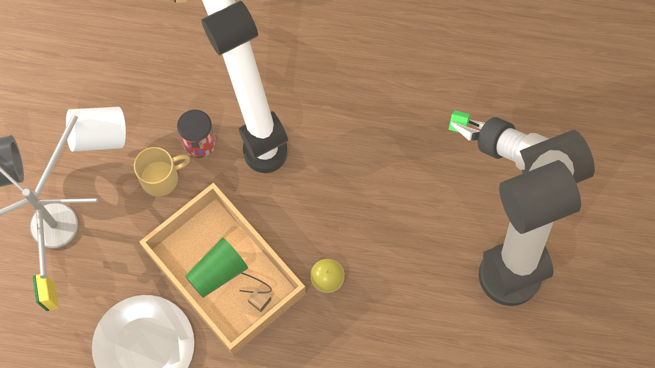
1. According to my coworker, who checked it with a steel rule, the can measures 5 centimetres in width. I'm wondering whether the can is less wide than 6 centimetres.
Yes.
